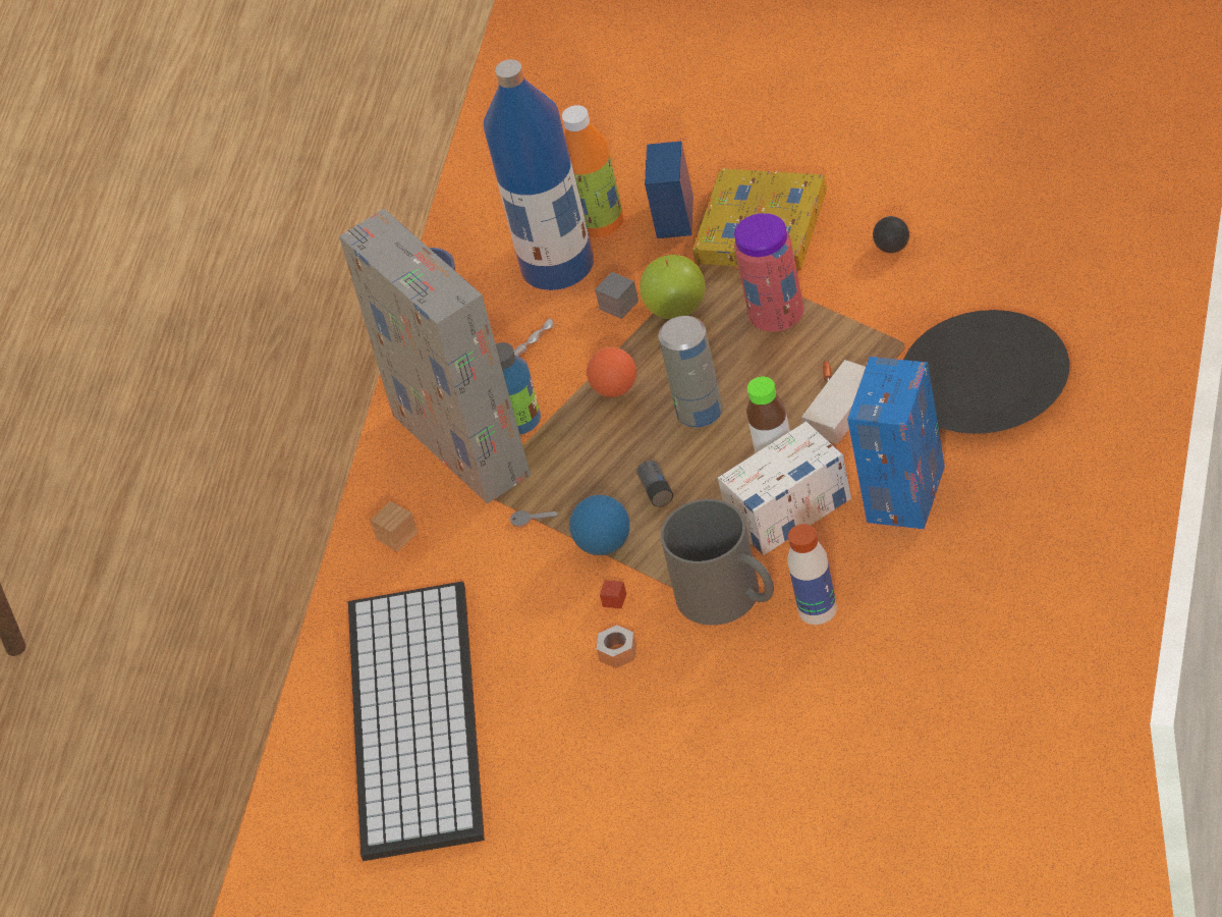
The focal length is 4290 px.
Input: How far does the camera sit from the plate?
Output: approx. 15.8 ft
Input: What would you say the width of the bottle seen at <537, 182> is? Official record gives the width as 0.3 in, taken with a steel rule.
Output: 0.3 in can't be right. It looks like about 0.3 ft.
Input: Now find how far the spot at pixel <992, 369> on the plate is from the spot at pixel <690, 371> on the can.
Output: approx. 1.1 ft
